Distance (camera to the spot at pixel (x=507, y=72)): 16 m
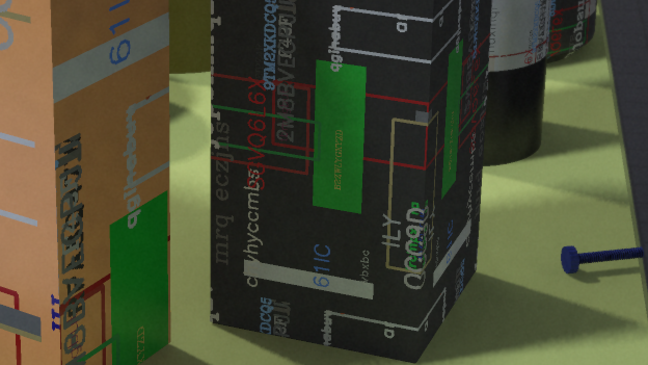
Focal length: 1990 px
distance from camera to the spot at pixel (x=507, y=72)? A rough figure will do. That 16 m doesn't fit this picture. I'd estimate 0.77 m.
